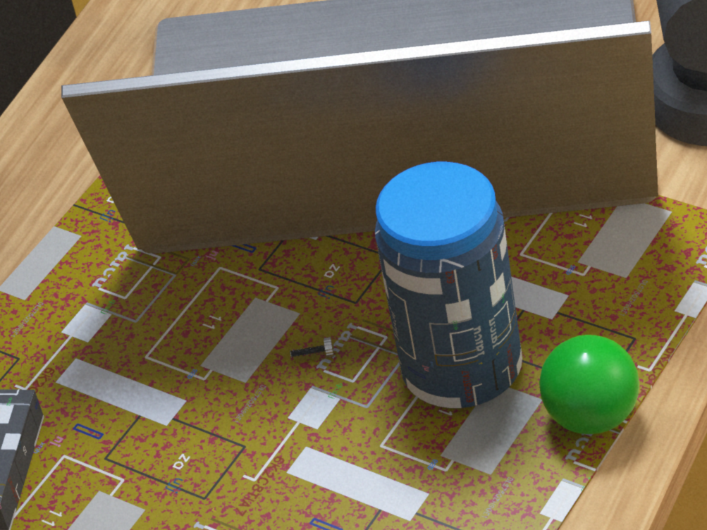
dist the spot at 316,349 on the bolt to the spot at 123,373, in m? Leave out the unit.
0.12

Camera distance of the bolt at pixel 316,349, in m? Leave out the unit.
1.47

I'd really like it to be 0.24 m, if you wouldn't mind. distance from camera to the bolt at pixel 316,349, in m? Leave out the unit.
1.47

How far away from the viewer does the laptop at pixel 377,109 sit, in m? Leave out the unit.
1.4

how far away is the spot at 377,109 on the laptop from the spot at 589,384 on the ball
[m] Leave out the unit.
0.2

